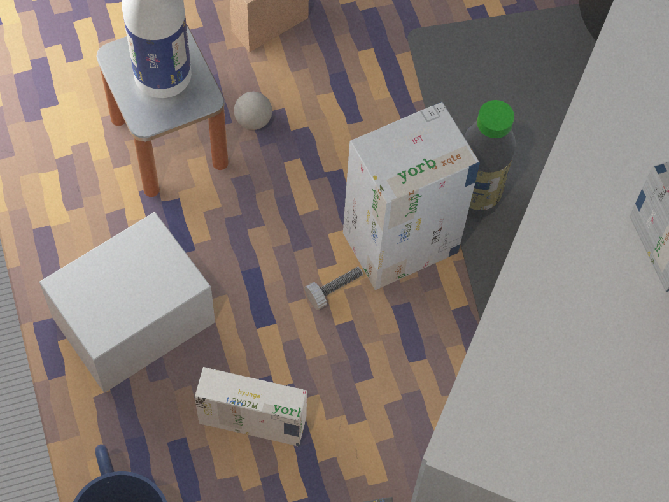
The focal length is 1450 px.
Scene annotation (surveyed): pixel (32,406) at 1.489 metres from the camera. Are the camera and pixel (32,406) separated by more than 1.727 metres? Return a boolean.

false

